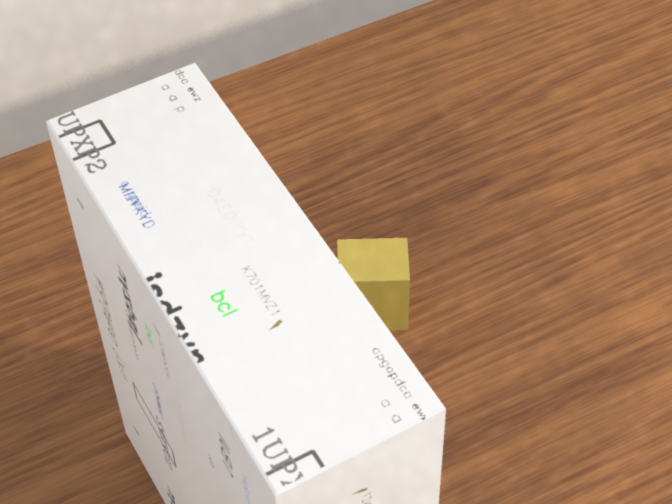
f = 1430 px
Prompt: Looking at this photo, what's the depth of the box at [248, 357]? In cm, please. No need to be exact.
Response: Seen from the camera, the box at [248, 357] lies at a depth of 42 cm.

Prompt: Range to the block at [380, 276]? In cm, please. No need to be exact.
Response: The camera sees the block at [380, 276] at a depth of 65 cm.

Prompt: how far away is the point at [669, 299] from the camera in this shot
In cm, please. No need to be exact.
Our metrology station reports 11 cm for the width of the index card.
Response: The z-distance from the camera to the point at [669, 299] is 68 cm.

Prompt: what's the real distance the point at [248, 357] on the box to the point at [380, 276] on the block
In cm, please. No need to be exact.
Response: From the point at [248, 357] on the box to the point at [380, 276] on the block it is 23 cm.

